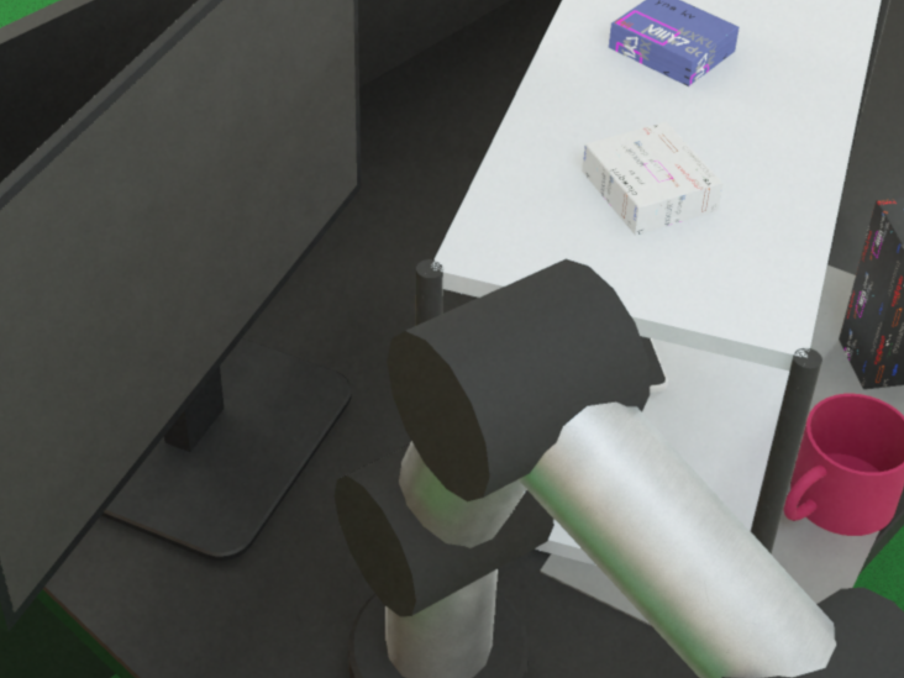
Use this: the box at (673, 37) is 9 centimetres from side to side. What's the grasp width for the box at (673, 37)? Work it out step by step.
Physical size ≈ 9.0 cm (from the question)
There's nothing to calculate: the width is 9.0 cm.
